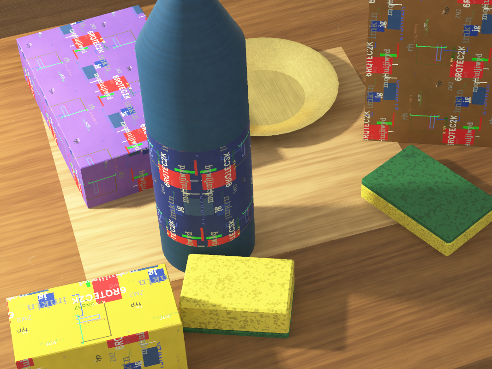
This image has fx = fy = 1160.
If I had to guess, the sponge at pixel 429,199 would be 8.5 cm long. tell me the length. 11.5 cm
